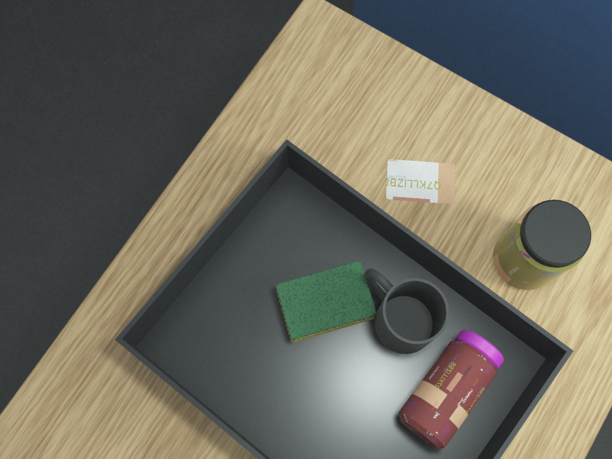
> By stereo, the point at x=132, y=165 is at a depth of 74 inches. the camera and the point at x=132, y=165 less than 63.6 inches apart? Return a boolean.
false
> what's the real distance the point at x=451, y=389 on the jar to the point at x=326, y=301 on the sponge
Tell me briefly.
Straight line: 7.6 inches.
